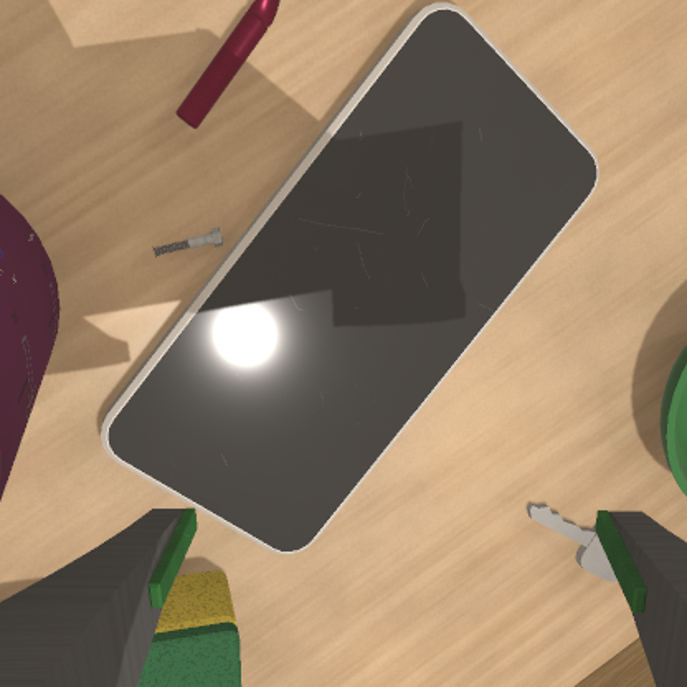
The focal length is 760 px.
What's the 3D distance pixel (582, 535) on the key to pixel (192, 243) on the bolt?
From pixel (582, 535) on the key to pixel (192, 243) on the bolt it is 17.5 cm.
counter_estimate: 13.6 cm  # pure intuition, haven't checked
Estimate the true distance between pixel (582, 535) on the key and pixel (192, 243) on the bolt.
Measured point to point, pixel (582, 535) on the key and pixel (192, 243) on the bolt are 17.5 cm apart.
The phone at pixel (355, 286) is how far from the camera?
The camera sees the phone at pixel (355, 286) at a depth of 22.2 cm.
